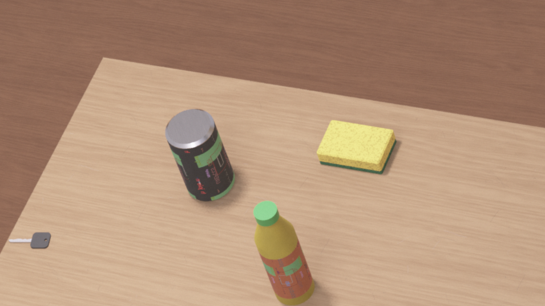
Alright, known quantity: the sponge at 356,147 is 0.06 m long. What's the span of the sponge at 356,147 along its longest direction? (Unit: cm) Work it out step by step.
Physical size ≈ 6.0 cm (your figure)
So the length is 6.0 cm.
